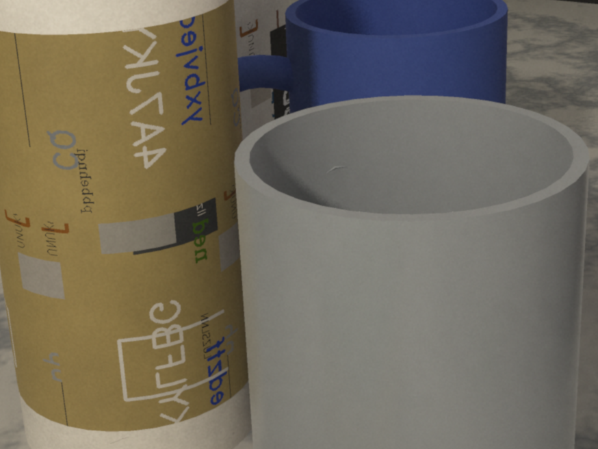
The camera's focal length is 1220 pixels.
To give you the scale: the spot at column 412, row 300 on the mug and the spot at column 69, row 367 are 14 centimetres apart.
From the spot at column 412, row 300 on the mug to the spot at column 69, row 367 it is 14 centimetres.
